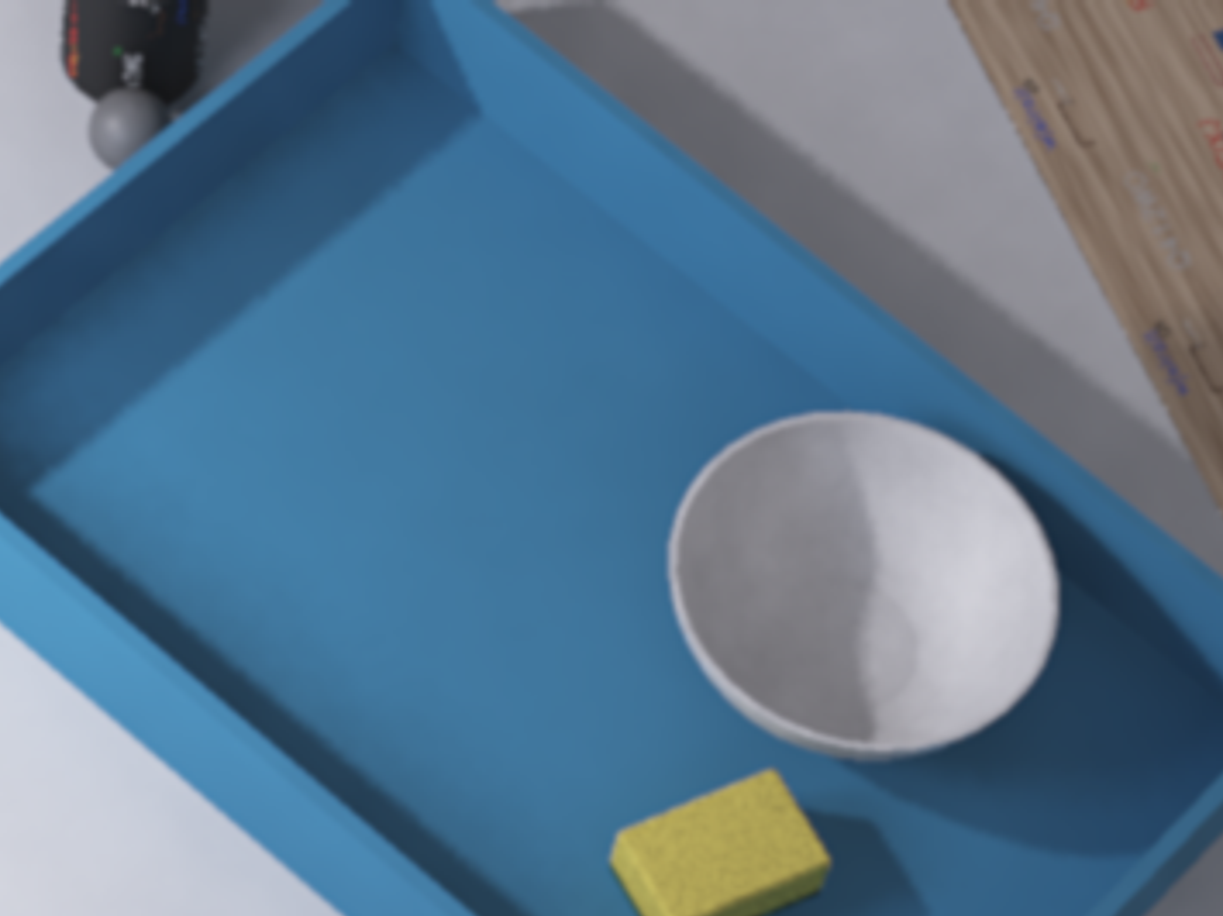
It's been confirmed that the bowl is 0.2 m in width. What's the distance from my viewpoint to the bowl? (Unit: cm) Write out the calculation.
True size ≈ 20.0 cm (your figure)
Opposite edges: (673, 587), (1055, 587)
Size in pixels = 1055 − 673 = 382 px
Focal length ≈ 4690 px
Depth = focal length × true size / size in pixels = 4690 × 20.0 / 382 = 245.5 cm
